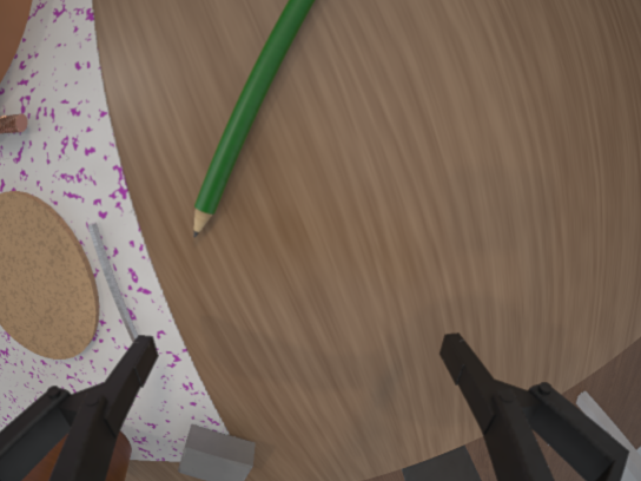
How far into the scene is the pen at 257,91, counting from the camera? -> approx. 10 cm
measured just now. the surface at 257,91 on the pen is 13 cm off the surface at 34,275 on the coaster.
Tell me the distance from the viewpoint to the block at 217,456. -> approx. 13.9 cm
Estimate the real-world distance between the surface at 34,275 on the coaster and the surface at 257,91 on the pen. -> 13 cm
